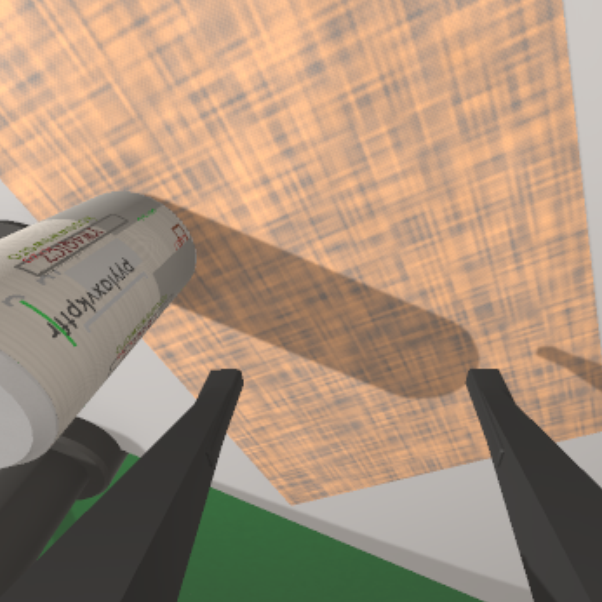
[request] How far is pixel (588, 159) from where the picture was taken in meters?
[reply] Roughly 0.16 m.
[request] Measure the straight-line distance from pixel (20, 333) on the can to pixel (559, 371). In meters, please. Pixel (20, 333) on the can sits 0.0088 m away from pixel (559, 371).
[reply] About 0.294 m, going by the photo. Is 0.0088 m a typo?
